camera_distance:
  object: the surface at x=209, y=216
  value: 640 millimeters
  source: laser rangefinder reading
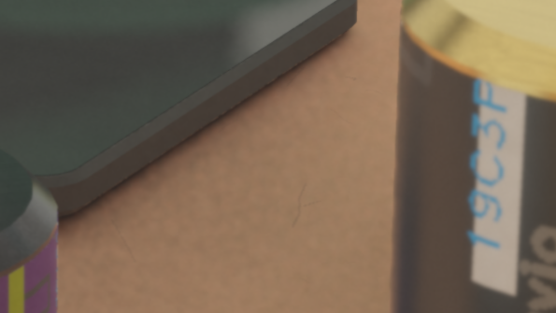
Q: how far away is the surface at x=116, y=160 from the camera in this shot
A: The depth is 648 millimeters.
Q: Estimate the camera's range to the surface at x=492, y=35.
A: The depth is 421 millimeters.
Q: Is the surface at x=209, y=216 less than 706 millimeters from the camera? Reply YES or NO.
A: YES
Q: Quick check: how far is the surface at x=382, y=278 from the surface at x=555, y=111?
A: Straight line: 204 millimeters.
